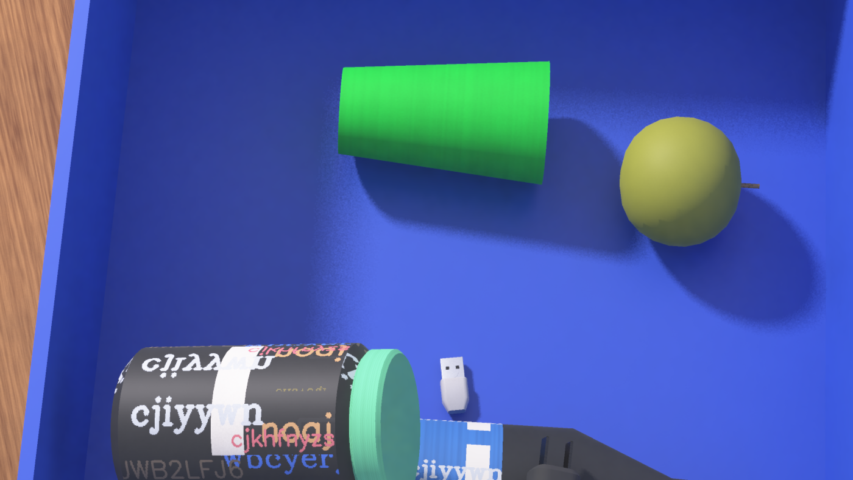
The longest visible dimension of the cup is 11 cm.
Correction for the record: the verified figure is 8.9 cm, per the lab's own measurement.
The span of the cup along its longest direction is 8.9 cm.
